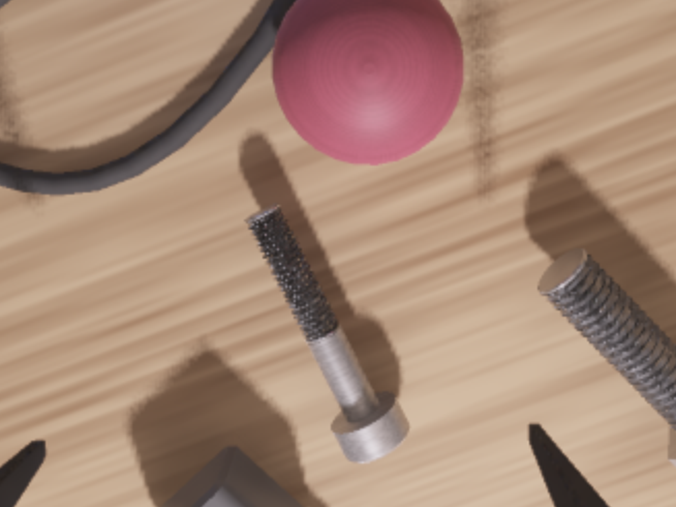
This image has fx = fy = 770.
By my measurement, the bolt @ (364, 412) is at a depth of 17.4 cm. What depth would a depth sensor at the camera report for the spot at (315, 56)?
~13.5 cm

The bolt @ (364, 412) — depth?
17.4 cm

